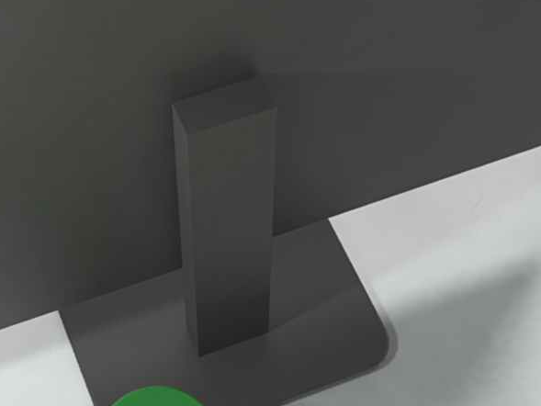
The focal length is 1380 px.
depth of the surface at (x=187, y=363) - 998 mm
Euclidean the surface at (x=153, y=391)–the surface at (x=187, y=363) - 131 mm
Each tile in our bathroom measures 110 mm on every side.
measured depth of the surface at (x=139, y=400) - 865 mm
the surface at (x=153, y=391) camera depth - 868 mm
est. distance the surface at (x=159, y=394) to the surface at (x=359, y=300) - 218 mm
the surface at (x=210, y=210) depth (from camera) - 850 mm
